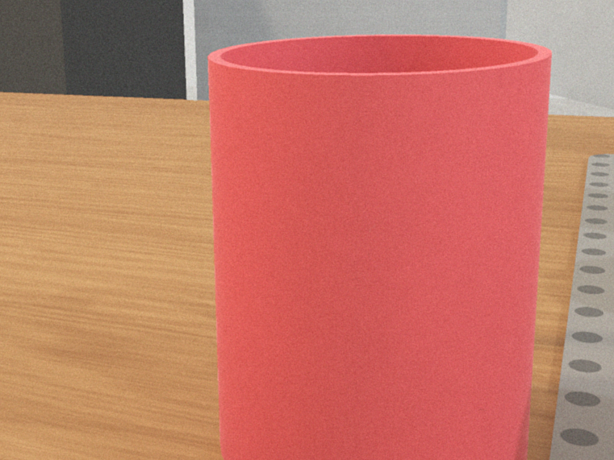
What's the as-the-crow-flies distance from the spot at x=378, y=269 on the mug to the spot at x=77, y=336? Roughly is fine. 6 inches
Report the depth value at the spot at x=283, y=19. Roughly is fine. 80 inches
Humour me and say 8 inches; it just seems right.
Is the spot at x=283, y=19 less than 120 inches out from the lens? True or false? true
